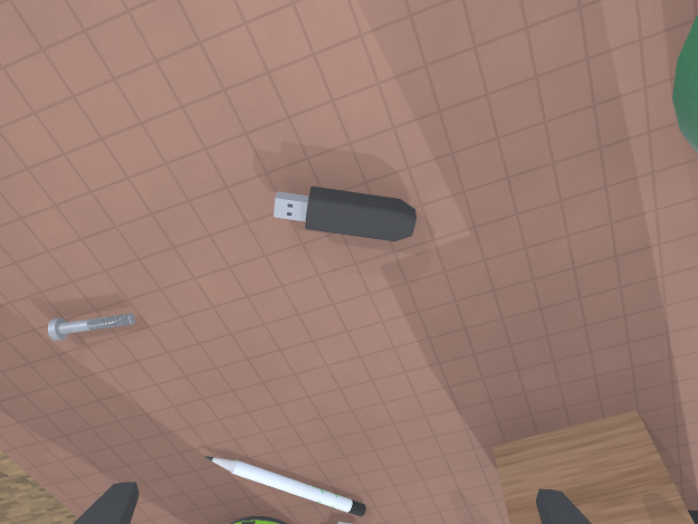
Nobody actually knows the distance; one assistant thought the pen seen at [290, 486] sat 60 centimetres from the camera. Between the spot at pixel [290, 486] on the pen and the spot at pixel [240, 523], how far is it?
4.8 centimetres.
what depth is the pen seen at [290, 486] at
31 centimetres.
